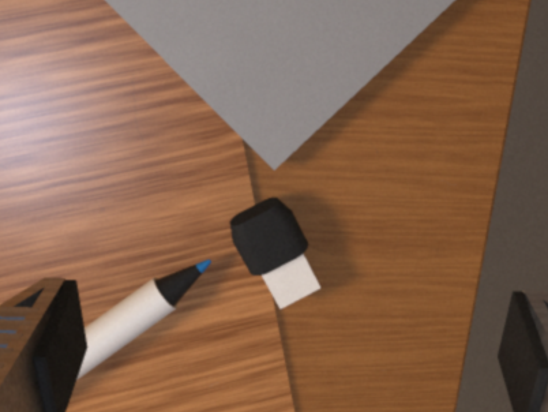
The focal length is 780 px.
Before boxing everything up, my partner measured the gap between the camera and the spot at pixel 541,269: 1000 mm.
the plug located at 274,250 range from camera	241 mm
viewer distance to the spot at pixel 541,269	1000 mm
